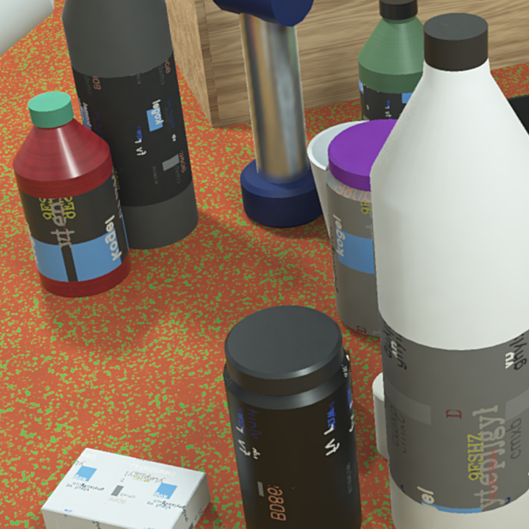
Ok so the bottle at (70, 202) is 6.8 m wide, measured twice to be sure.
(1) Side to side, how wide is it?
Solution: It looks closer to 6.8 centimetres, so I'd double-check that 6.8 m.
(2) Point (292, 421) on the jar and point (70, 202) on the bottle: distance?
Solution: about 33.1 centimetres
